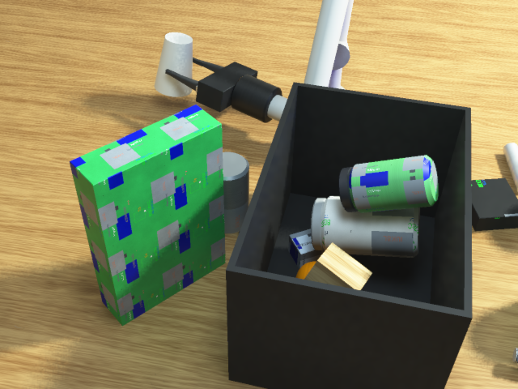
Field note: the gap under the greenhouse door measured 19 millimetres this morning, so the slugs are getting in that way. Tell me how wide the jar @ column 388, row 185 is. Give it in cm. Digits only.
6.5
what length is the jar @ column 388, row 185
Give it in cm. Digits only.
12.9
